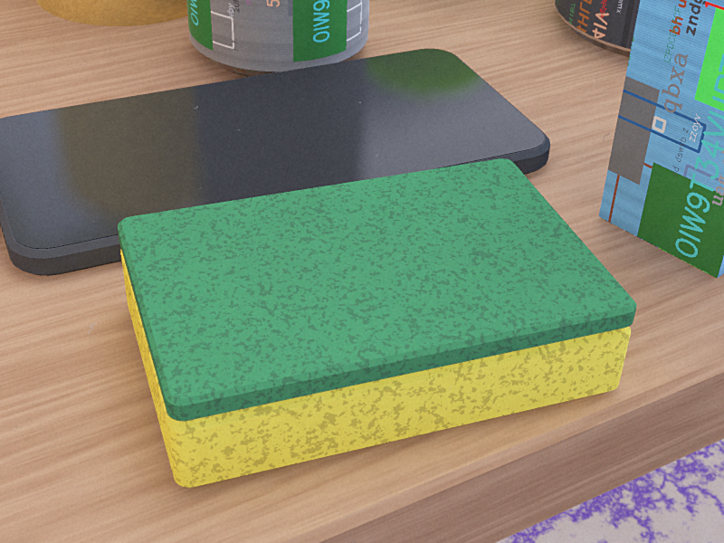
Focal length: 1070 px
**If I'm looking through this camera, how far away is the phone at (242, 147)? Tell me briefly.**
About 30.9 cm from the camera.

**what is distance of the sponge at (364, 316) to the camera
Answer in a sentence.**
The depth is 22.1 cm.

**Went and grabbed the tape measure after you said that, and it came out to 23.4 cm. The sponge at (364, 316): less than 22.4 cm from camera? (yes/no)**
no

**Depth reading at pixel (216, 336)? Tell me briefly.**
22.7 cm.

